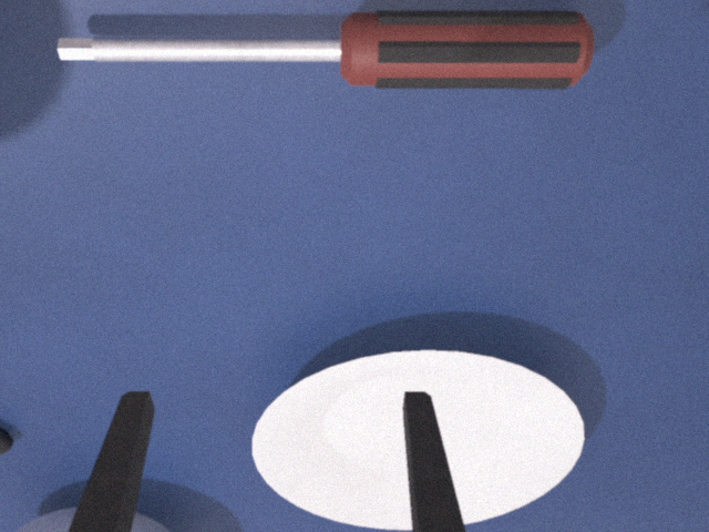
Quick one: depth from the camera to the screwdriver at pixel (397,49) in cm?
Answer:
I'd say 18.6 cm.
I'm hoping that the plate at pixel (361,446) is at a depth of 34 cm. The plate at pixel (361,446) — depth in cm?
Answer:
Approximately 35.1 cm.
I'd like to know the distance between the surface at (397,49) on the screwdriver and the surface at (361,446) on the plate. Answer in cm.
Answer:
About 22.2 cm apart.
